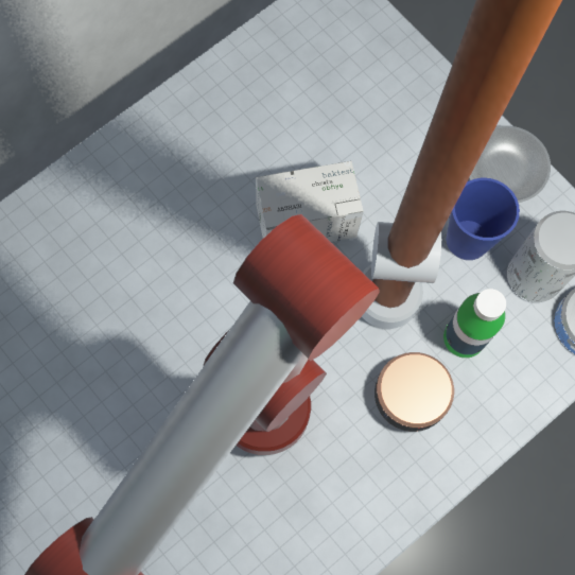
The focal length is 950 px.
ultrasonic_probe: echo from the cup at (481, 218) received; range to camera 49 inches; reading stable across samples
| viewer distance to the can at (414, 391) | 45 inches. |
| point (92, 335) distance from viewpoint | 47 inches. |
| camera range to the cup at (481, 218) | 49 inches. |
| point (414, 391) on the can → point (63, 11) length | 25 inches. |
